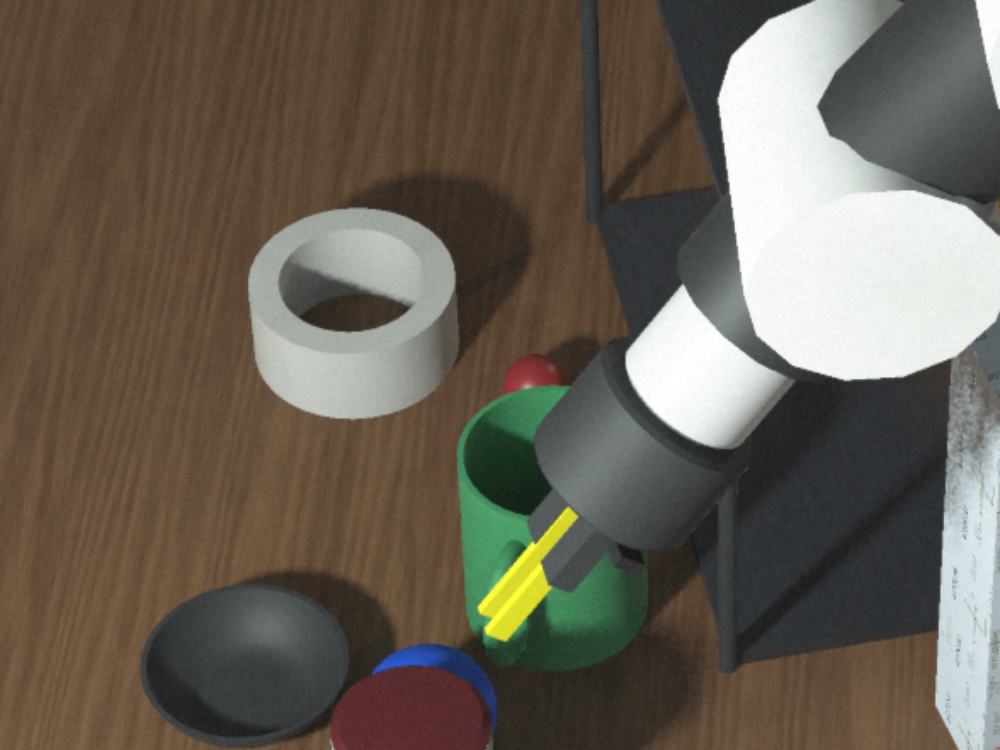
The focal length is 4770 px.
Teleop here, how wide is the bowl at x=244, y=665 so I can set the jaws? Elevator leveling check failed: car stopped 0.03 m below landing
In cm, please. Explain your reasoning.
Distance from the camera ~ 232.0 cm
Edge pixels: (140, 665), (347, 665)
Size in the image = 347 - 140 = 207 px
Physical size = distance from the camera * size in the image / focal length = 232.0 * 207 / 4770 = 10.1 cm
